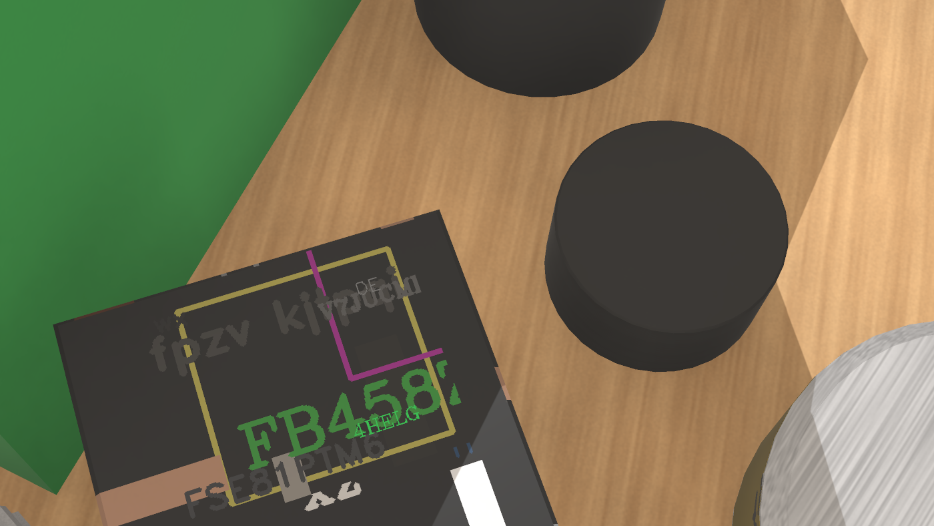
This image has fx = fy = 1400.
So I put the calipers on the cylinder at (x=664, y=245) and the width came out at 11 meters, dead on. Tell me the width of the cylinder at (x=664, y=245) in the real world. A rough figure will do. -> I think there's been a mix-up: it looks like 0.05 meters, not 11 meters.
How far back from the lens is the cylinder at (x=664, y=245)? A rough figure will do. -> 0.28 meters
